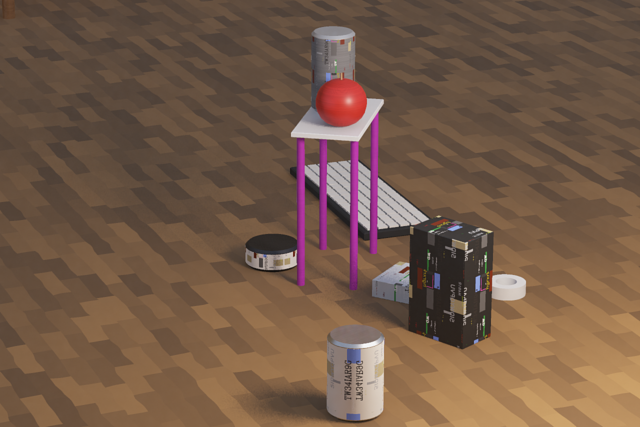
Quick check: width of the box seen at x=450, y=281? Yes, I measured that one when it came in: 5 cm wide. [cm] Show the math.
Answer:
Actual span = 5.0 cm, as given
There's nothing to calculate: the width is 5.0 cm.
